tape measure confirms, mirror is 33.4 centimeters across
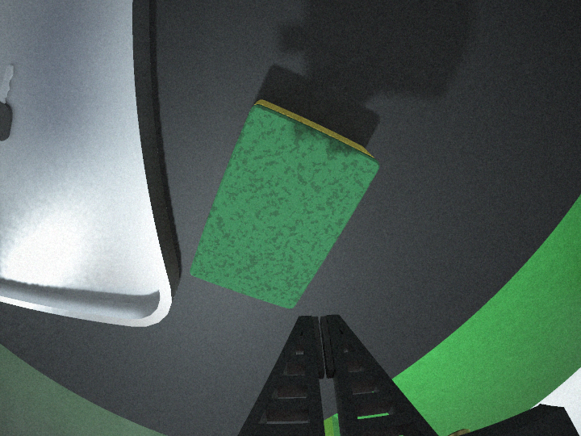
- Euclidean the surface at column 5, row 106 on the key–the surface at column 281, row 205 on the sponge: 20.1 centimeters
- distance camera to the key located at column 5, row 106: 12.8 centimeters
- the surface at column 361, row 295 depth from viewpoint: 20.9 centimeters
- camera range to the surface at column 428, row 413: 188.1 centimeters
